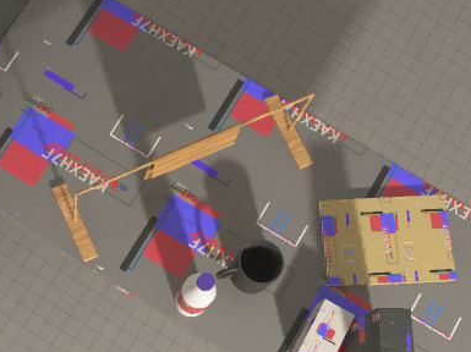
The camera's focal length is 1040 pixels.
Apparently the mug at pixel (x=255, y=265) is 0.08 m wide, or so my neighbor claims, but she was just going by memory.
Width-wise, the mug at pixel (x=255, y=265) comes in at 0.11 m.
